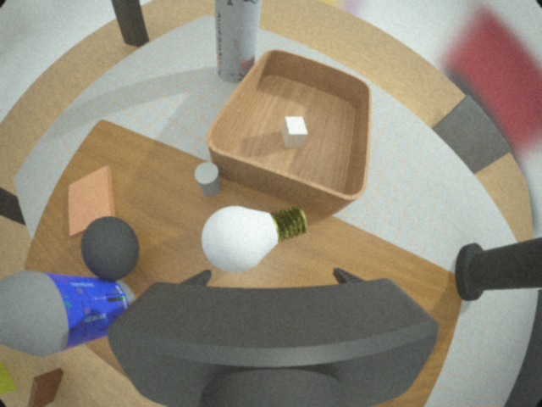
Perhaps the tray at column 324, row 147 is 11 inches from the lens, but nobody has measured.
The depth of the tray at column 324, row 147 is 9.1 inches.
